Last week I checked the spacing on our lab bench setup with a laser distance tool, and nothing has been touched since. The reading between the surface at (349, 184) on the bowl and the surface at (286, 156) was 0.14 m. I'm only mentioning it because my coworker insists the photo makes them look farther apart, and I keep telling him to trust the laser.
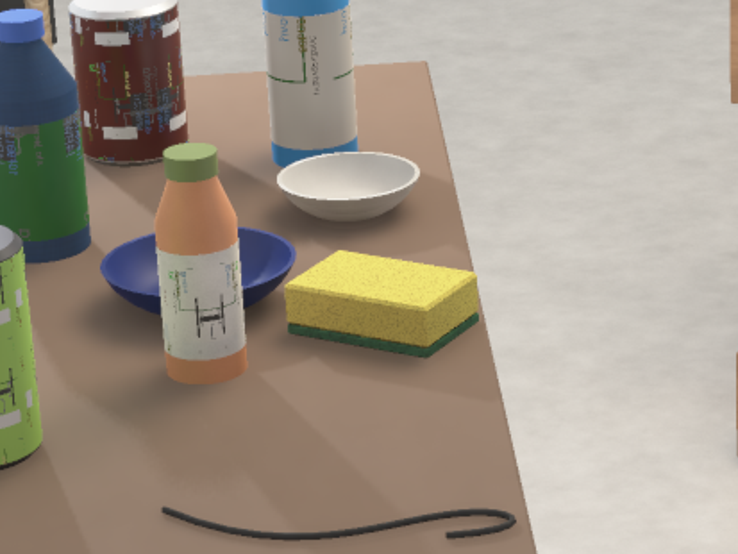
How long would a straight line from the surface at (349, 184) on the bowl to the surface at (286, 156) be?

0.14 m

